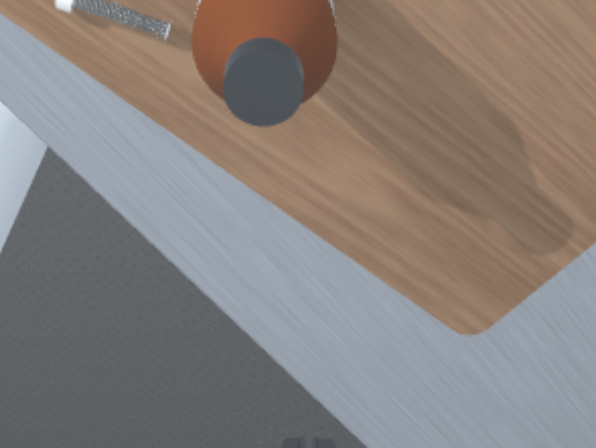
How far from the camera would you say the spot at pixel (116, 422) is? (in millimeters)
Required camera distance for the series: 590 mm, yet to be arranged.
1744
